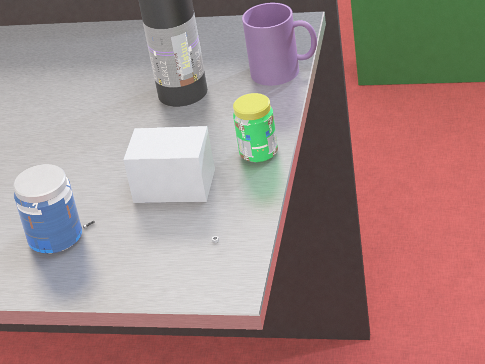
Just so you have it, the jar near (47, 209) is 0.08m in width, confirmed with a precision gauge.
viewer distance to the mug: 2.02m
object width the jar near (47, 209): 0.08m
